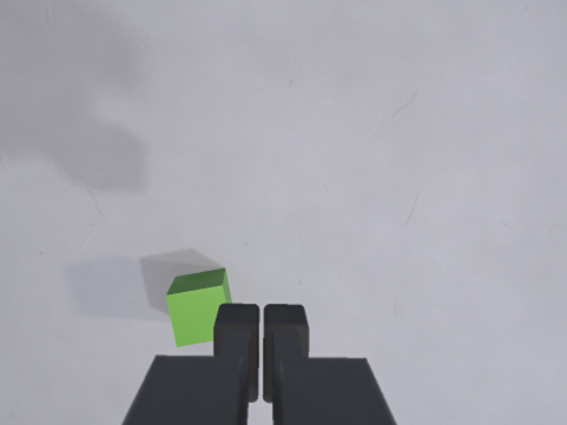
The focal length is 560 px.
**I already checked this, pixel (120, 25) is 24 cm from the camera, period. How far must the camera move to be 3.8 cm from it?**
20.2 cm

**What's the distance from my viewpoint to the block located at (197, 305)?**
22.9 cm

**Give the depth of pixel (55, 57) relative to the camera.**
24 cm

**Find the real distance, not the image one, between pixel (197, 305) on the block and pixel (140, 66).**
10.6 cm

